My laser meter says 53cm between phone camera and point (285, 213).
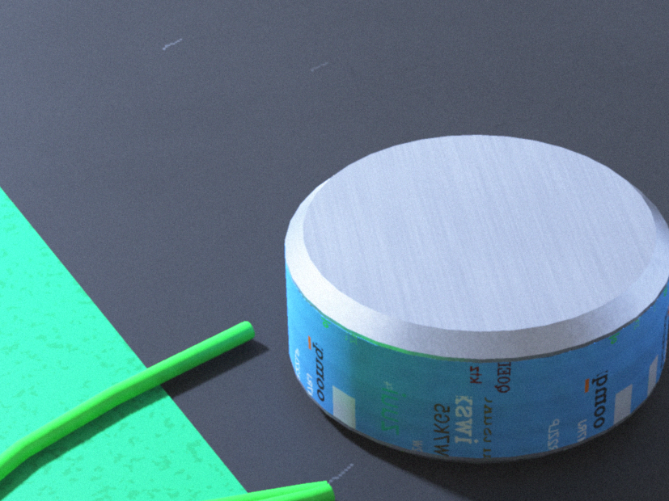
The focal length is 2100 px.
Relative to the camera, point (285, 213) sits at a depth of 53cm.
